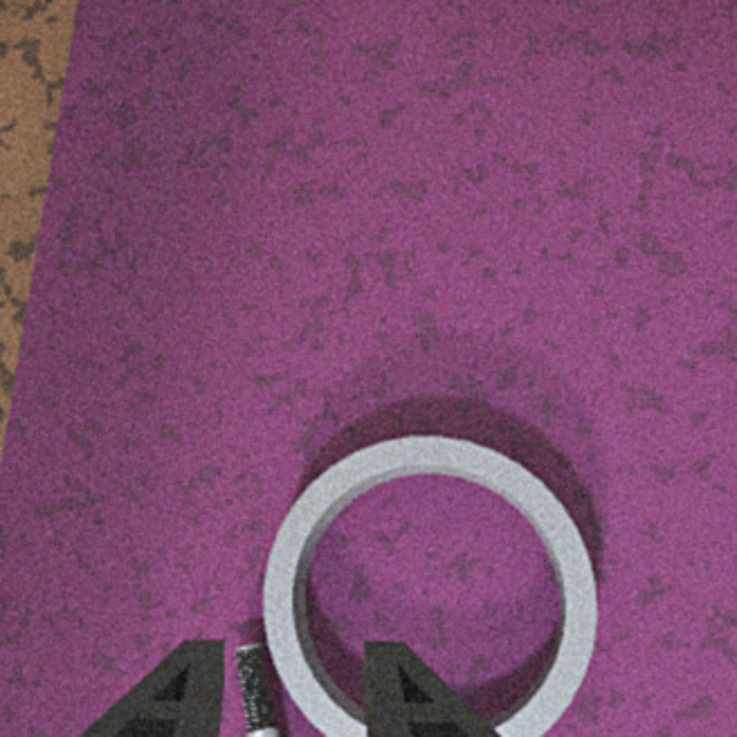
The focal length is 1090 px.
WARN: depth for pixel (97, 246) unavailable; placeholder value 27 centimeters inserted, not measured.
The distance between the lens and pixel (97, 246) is 36 centimeters.
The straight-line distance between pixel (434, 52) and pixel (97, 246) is 13 centimeters.
